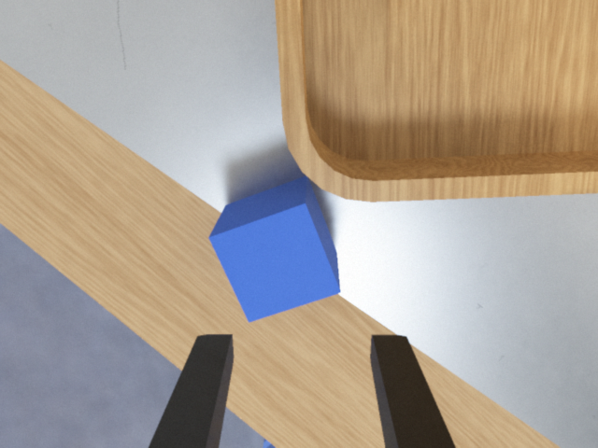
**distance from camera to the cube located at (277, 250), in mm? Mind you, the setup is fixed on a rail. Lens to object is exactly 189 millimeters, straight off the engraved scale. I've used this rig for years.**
189 millimeters

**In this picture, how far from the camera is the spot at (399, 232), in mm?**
roughly 224 millimeters

